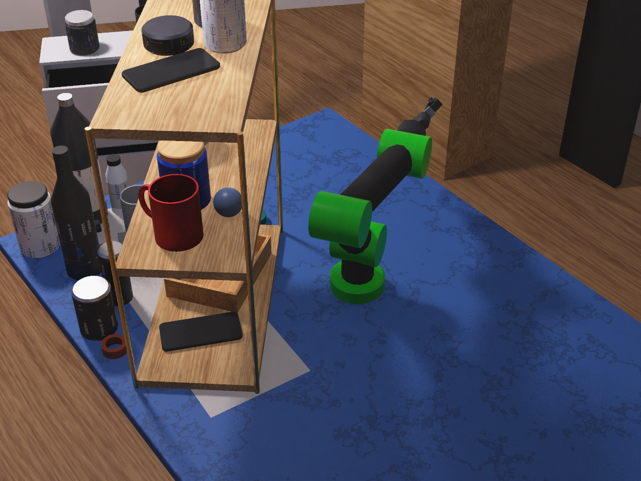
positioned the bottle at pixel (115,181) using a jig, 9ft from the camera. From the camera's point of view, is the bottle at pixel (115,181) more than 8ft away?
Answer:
Yes.
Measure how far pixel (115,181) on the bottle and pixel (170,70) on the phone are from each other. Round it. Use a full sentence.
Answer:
Measured point to point, pixel (115,181) on the bottle and pixel (170,70) on the phone are 3ft apart.
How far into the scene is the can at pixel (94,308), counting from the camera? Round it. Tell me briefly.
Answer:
The can at pixel (94,308) sits 8ft from the camera.
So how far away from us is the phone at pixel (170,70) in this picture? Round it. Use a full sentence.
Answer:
The distance between the lens and the phone at pixel (170,70) is 6ft.
